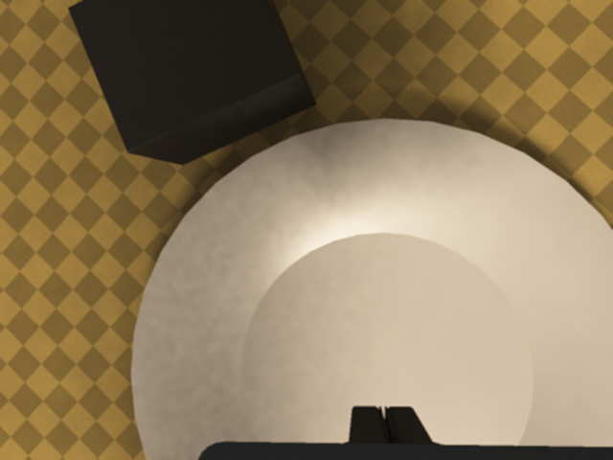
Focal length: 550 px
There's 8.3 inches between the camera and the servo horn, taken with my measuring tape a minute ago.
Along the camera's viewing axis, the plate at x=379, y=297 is 9.6 inches out.
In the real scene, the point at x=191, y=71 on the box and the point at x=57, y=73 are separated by 4.2 inches, point to point.
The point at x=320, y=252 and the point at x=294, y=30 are 4 inches apart.
